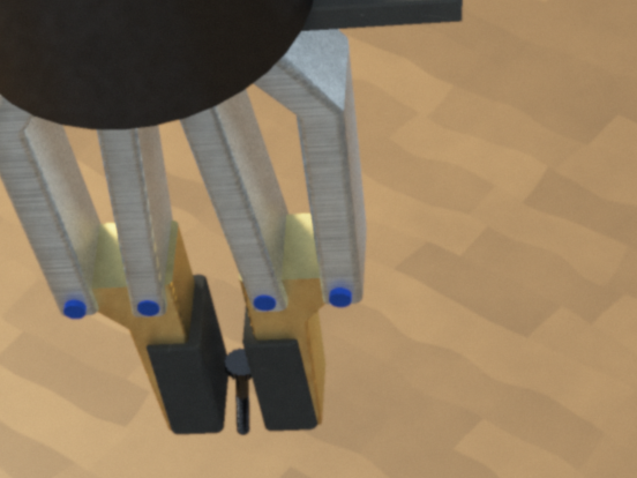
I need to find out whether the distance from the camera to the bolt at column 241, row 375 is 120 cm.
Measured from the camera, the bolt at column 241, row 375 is 60.6 cm away.
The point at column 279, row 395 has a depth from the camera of 60 cm.
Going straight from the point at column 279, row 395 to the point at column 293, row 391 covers 0.3 cm.
